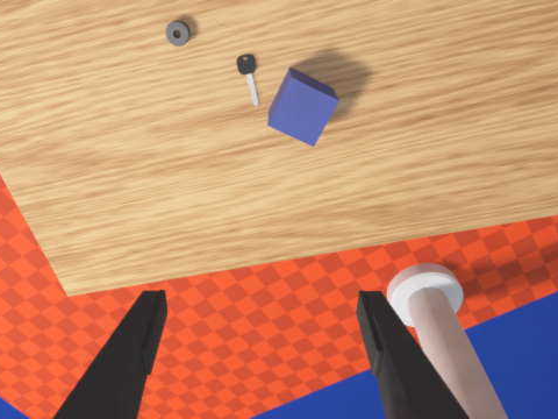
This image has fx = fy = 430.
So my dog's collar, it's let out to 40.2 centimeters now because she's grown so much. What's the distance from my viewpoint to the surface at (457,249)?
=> The surface at (457,249) has a depth from the camera of 54 centimeters.
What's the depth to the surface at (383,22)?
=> In camera coordinates, the surface at (383,22) has a depth of 41.4 centimeters.
